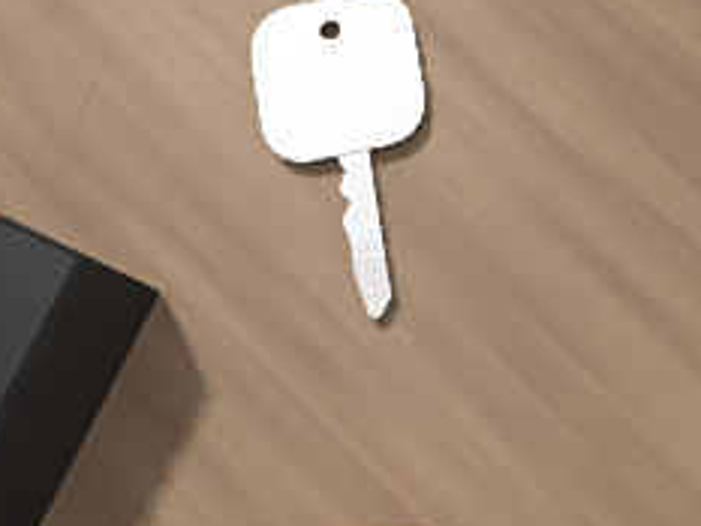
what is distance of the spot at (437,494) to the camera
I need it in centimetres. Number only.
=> 16.9
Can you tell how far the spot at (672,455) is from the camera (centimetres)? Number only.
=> 16.2
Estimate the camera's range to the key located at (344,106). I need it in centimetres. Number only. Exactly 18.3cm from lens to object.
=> 18.3
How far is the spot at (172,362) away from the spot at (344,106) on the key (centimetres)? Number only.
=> 5.1
